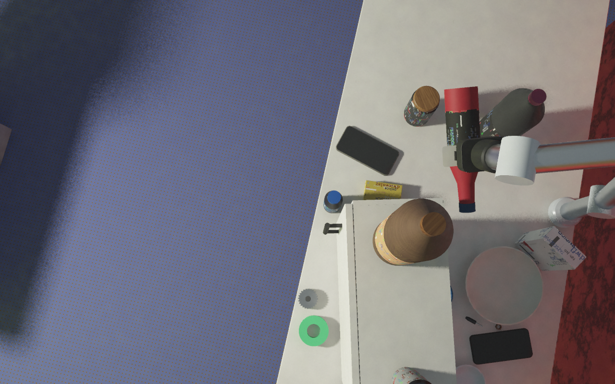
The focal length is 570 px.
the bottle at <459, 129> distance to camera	1022 millimeters
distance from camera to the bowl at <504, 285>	1358 millimeters
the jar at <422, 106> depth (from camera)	1295 millimeters
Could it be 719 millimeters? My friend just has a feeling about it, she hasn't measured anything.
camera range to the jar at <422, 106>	1295 millimeters
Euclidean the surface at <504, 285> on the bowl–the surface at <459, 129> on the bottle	517 millimeters
